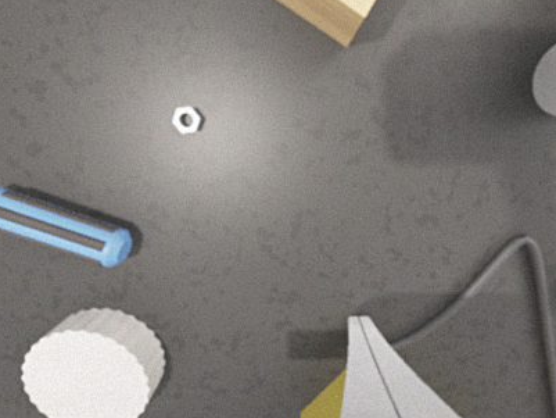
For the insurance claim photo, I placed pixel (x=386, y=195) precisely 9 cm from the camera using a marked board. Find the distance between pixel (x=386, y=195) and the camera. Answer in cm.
9 cm.
